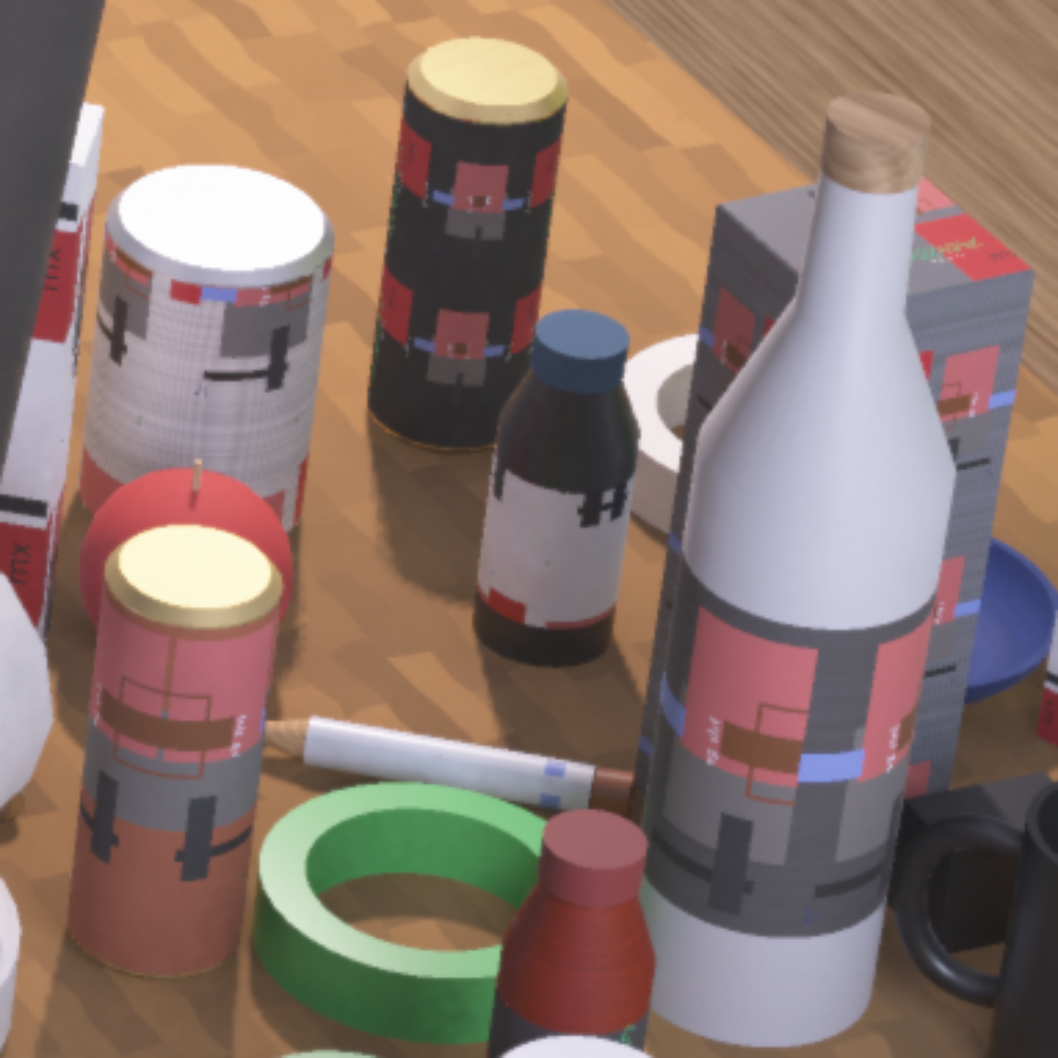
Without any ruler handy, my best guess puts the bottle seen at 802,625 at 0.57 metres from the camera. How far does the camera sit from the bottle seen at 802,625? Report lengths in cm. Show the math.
True span ≈ 7.4 cm
Opposite edges: (683, 548), (934, 588)
Apparent span = √((934 − 683)² + (588 − 548)²) = 254 px
Focal length ≈ 8850 px
Distance = focal length × true span ÷ apparent span = 8850 × 7.4 ÷ 254 = 257.8 cm
